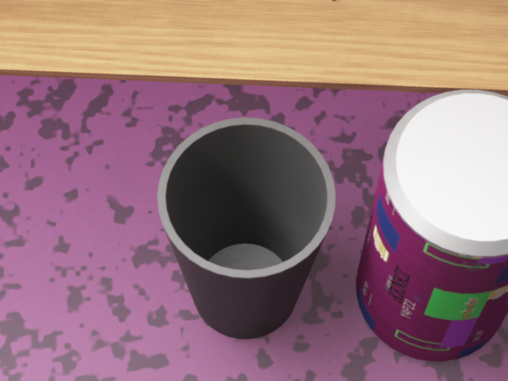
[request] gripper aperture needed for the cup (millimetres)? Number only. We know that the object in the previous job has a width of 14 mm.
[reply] 63
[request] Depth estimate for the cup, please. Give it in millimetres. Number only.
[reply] 529
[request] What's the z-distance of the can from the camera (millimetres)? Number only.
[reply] 421
